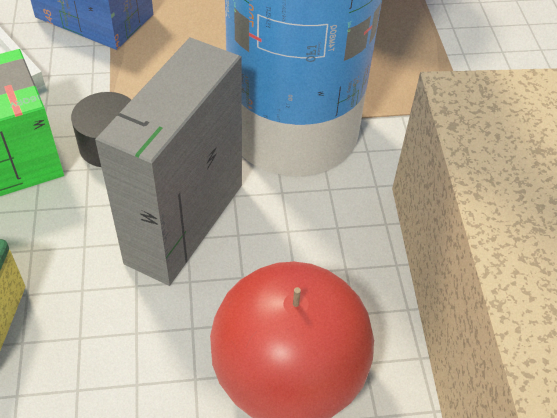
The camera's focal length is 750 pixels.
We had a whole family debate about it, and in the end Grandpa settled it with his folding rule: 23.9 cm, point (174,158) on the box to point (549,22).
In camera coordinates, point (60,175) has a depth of 31 cm.
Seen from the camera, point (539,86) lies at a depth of 26 cm.
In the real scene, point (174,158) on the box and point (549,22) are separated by 23.9 cm, point to point.
